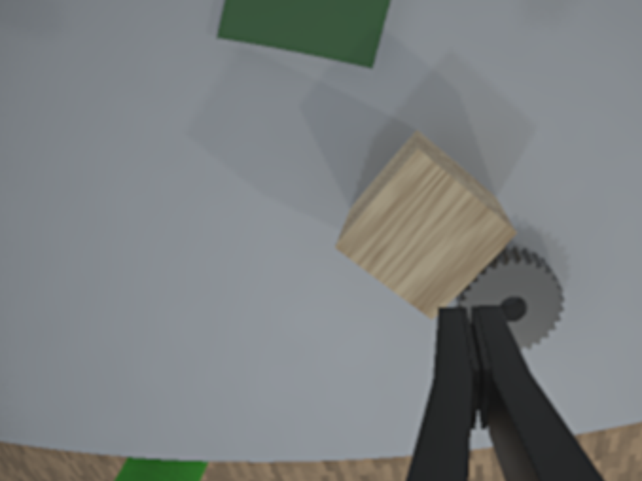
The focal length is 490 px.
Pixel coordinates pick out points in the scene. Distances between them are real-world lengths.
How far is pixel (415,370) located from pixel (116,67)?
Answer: ~8.1 inches
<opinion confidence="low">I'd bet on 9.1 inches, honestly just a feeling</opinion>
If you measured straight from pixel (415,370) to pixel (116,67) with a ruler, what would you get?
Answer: ~8.1 inches
